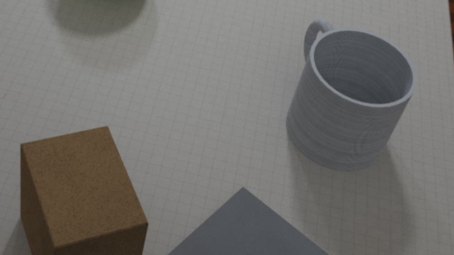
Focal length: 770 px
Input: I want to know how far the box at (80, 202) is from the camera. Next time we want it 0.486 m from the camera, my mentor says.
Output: 0.46 m
